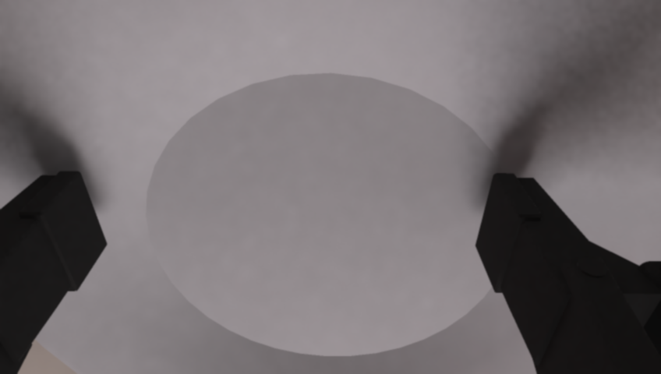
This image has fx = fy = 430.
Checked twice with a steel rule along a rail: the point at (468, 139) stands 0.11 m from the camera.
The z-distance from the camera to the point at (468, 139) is 0.11 m.
